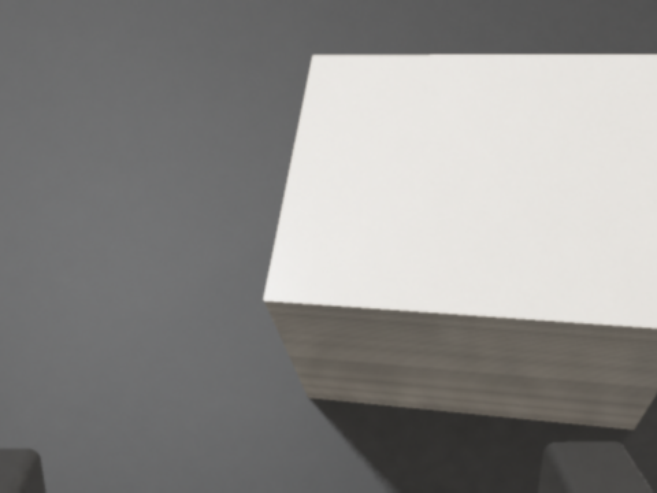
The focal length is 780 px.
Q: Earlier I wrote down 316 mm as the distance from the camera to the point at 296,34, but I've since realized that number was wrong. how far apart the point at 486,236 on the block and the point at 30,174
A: approx. 125 mm
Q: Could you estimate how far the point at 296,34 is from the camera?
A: approx. 205 mm
